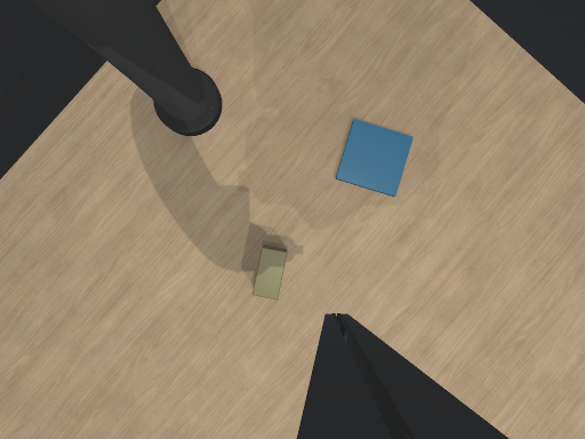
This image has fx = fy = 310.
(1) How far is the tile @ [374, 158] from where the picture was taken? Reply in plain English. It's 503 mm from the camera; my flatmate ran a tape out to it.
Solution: Along the camera's viewing axis, the tile @ [374, 158] is 503 mm out.
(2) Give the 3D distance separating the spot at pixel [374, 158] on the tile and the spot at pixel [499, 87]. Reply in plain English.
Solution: The distance from the spot at pixel [374, 158] on the tile to the spot at pixel [499, 87] is 248 mm.
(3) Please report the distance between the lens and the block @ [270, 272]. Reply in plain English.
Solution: The distance from the camera to the block @ [270, 272] is 458 mm.
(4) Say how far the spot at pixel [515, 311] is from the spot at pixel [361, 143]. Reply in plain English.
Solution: A straight line from the spot at pixel [515, 311] to the spot at pixel [361, 143] would be 384 mm long.
